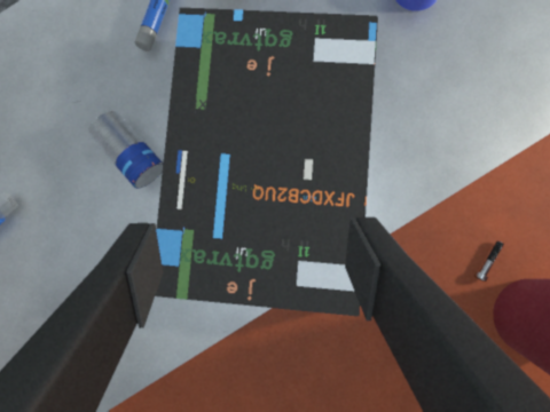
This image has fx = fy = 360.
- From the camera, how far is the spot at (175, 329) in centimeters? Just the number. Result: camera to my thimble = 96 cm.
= 25
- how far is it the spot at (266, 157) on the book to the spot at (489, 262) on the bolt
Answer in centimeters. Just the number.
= 16.3
